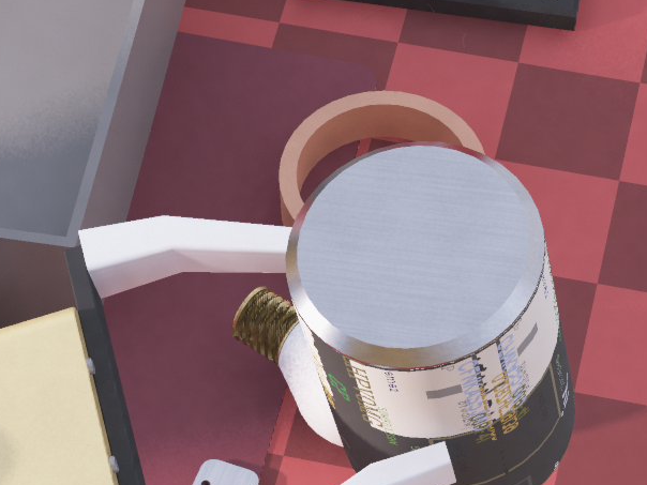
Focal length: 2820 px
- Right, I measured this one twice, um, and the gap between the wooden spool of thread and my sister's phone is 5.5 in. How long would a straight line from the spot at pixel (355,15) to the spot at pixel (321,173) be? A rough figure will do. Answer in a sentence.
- The straight-line distance between the spot at pixel (355,15) and the spot at pixel (321,173) is 4 in.
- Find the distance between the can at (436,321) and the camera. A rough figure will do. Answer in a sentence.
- The camera depth at the can at (436,321) is 31 in.
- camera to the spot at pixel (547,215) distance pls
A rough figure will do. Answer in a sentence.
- The depth of the spot at pixel (547,215) is 49 in.
